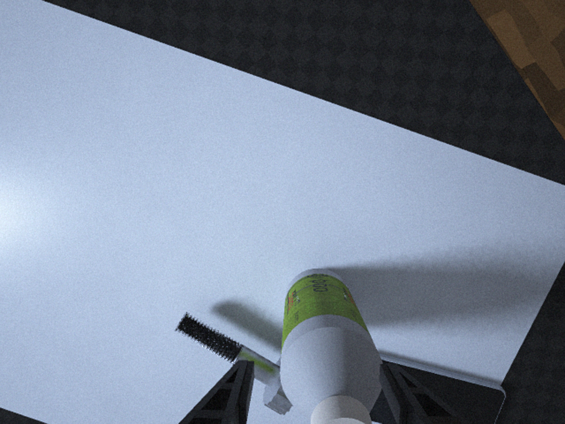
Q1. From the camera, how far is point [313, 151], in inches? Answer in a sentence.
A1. It's about 10.3 in away.

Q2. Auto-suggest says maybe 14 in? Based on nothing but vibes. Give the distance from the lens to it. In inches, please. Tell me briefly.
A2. Somewhere near 10.3 in.

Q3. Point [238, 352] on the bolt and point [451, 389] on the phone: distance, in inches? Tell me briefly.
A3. About 8.4 in apart.

